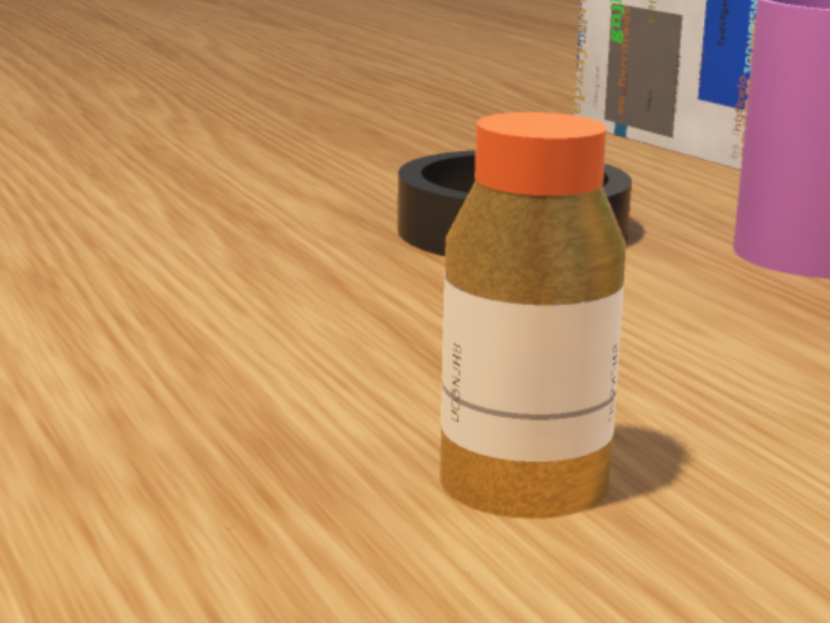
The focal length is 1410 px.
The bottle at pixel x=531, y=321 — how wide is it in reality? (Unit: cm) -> 4.1
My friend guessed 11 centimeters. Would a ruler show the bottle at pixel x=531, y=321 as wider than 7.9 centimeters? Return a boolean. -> false
